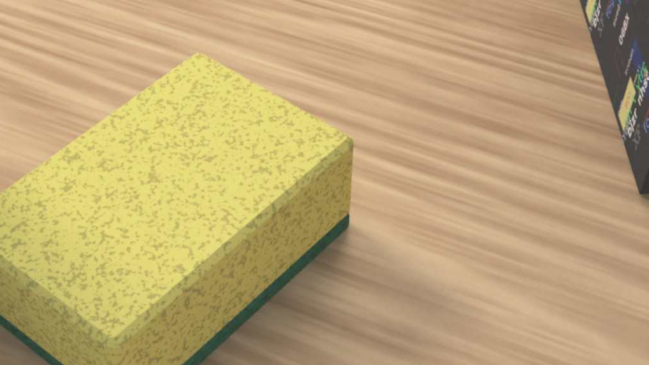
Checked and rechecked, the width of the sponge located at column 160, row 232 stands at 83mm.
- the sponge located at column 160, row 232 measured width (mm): 83
